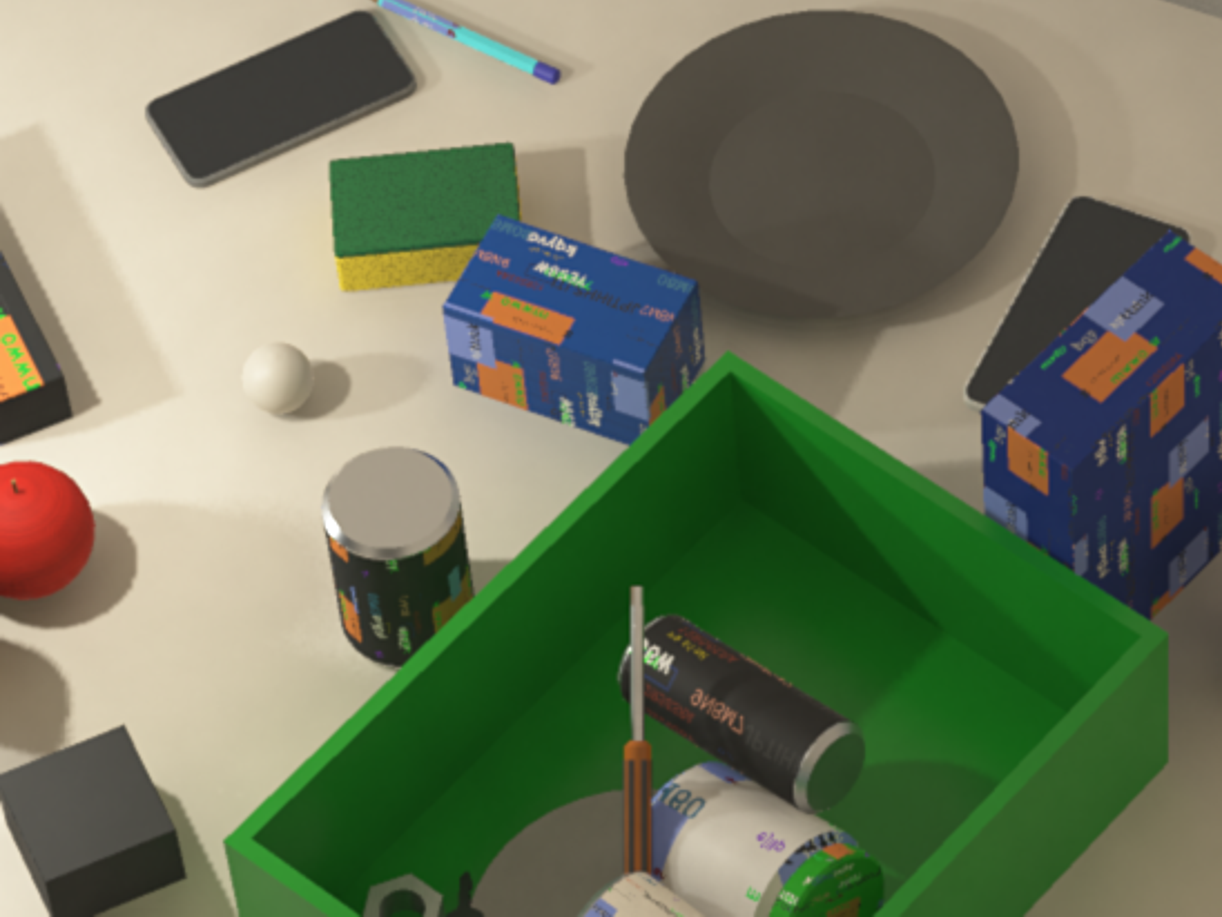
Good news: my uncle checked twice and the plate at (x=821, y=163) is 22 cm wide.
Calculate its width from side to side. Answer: 22 cm
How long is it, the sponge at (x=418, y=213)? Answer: around 10 cm
